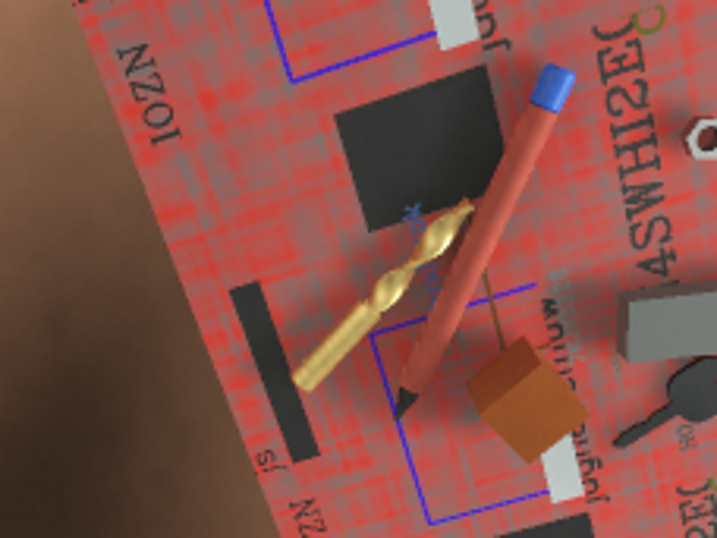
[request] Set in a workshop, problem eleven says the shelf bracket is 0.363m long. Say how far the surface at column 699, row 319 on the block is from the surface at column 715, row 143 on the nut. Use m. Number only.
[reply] 0.059
